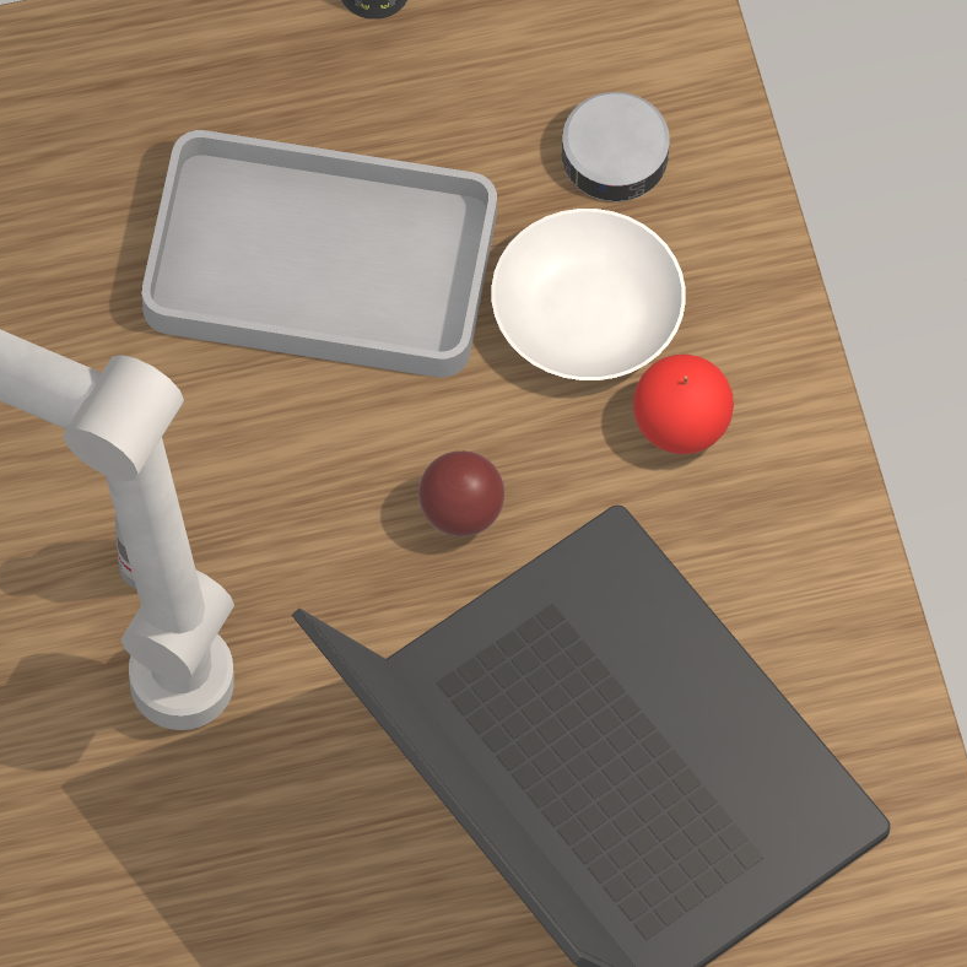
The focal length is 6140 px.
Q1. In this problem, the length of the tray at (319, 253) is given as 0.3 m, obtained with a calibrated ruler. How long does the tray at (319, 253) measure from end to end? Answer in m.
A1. 0.3 m

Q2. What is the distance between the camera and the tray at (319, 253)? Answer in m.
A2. 5.55 m

